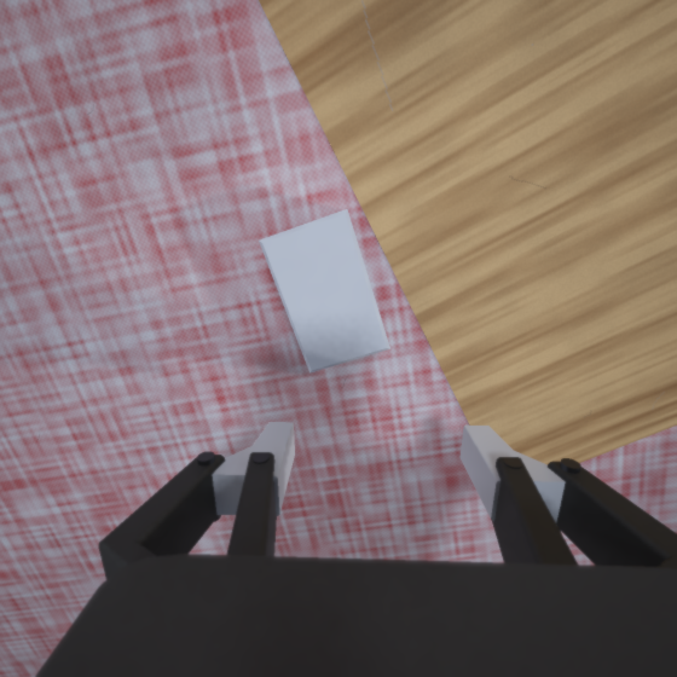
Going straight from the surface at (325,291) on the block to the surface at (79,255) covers 10.9 centimeters.
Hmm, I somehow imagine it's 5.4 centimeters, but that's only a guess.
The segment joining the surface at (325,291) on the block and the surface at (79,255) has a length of 10.9 centimeters.
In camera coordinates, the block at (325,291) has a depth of 12.1 centimeters.
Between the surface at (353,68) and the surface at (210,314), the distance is 10.8 centimeters.
